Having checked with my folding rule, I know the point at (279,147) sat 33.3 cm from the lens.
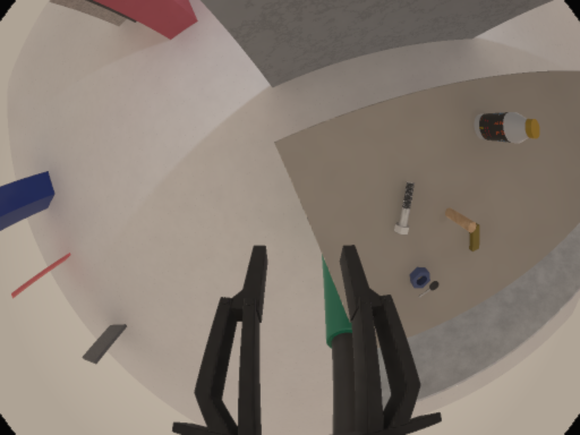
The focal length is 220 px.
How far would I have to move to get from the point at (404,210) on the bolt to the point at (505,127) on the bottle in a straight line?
23.2 cm
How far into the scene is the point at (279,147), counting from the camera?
33.3 cm
